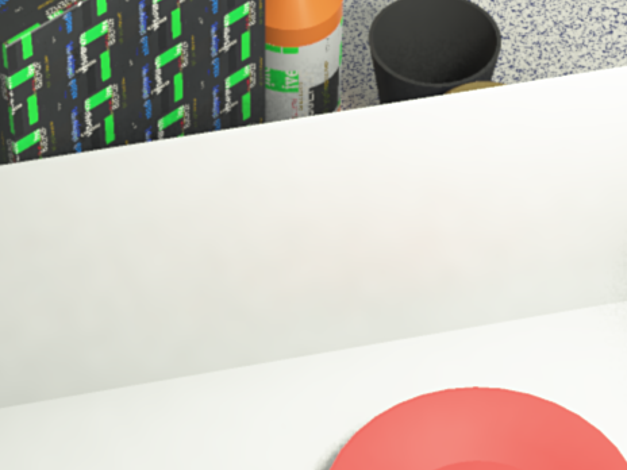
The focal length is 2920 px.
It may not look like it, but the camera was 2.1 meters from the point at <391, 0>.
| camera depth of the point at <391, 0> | 2.1 meters. |
